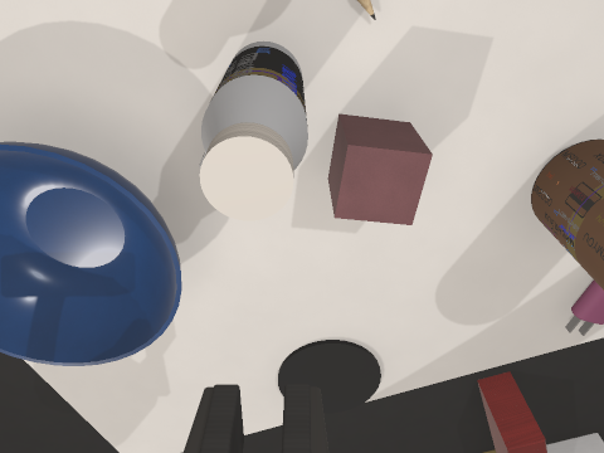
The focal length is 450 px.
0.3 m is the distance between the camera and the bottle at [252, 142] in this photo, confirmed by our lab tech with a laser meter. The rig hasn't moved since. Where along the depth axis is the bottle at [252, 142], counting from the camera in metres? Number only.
0.3
